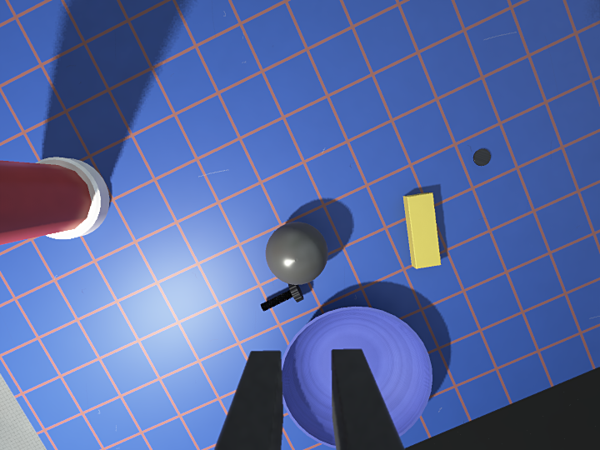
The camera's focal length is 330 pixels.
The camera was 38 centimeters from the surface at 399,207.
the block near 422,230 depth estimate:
37 centimeters
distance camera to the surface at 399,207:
38 centimeters
